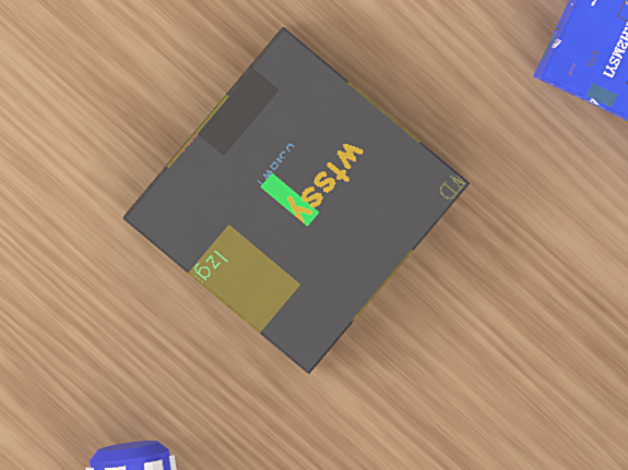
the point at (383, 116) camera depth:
1.21 metres.
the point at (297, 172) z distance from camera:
1.21 metres.
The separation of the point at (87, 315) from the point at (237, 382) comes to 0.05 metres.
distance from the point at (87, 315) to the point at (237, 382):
0.05 metres.
